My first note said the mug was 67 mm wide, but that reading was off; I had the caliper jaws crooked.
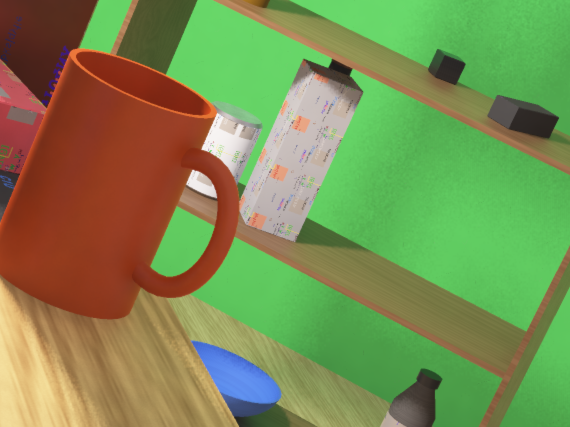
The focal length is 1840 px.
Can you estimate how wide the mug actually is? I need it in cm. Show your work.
Depth ≈ 82.7 cm
Edges: (27, 156), (232, 240)
Size in the image = √((232 − 27)² + (240 − 156)²) = 222 px
True size = depth × size in the image / focal length = 82.7 × 222 / 1840 = 10.0 cm
